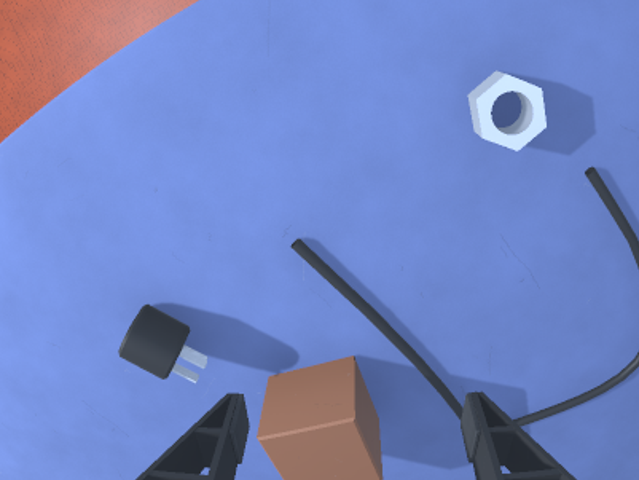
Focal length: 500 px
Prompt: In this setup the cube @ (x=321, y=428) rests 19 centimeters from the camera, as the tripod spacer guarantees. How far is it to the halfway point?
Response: 9.5 centimeters

